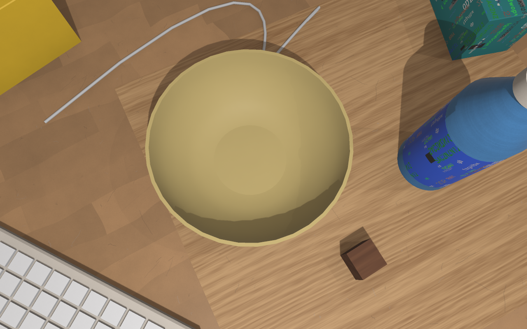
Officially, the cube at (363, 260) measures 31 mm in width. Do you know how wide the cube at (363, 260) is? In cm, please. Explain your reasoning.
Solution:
Real size ≈ 3.1 cm, as given
No estimate is needed, so the answer is 3.1 cm.
